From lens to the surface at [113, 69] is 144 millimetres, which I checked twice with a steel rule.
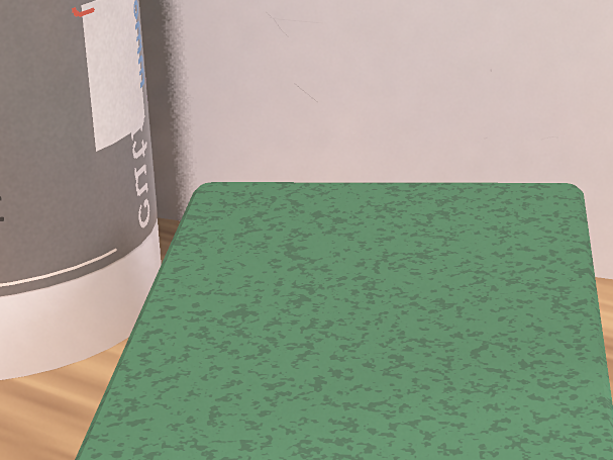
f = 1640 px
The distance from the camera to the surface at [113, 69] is 144 millimetres.
